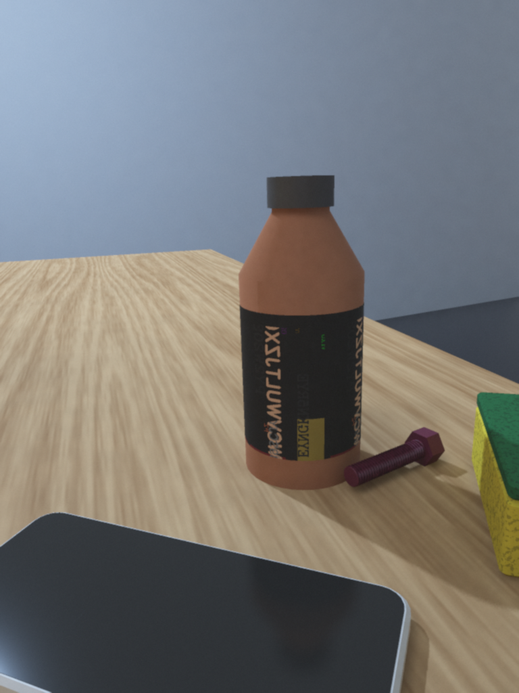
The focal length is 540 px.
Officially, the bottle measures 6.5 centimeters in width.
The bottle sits 26.8 centimeters from the camera.
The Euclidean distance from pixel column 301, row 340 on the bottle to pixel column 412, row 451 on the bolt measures 9.8 centimeters.
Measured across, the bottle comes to 6.5 centimeters.
